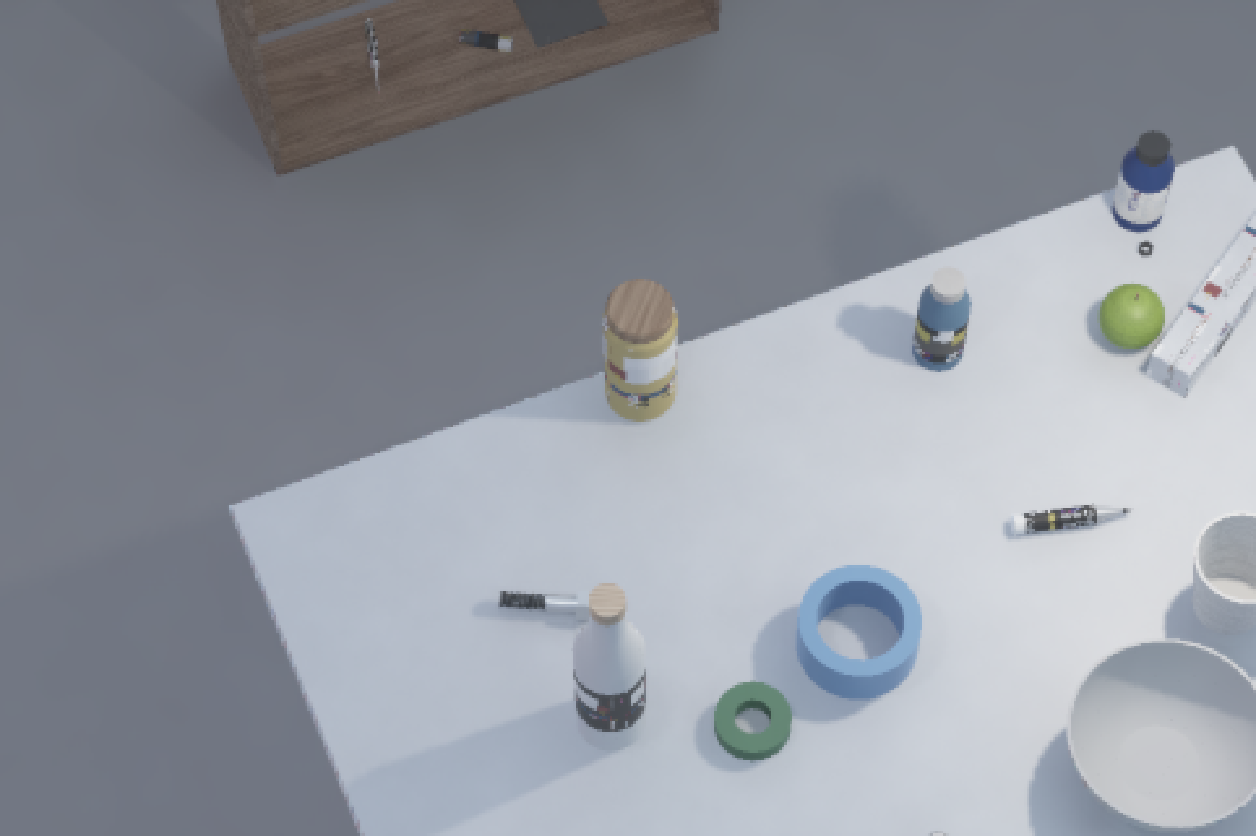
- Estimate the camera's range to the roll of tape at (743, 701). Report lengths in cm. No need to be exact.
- 257 centimeters
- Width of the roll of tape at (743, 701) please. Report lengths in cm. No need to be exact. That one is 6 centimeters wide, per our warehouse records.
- 6 centimeters
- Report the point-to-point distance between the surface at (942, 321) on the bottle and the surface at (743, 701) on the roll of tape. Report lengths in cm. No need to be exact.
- 36 centimeters
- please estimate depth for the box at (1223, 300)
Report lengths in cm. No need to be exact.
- 253 centimeters
